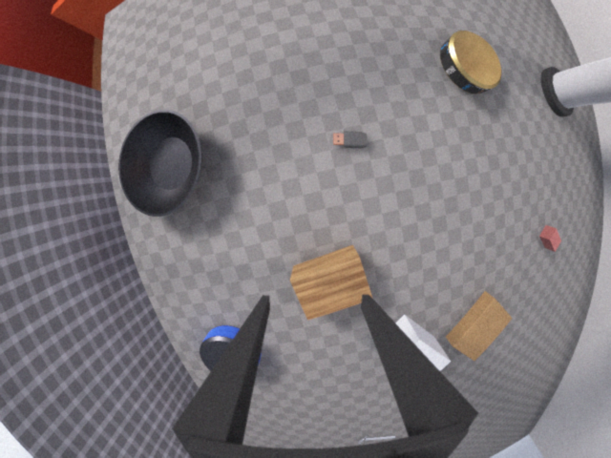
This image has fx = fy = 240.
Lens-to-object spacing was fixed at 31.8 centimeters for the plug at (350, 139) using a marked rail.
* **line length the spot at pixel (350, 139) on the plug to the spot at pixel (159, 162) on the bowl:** 29.9 centimeters
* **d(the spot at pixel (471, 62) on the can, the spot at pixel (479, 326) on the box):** 45 centimeters
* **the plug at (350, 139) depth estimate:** 31.8 centimeters
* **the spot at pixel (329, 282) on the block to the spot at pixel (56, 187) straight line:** 73.2 centimeters
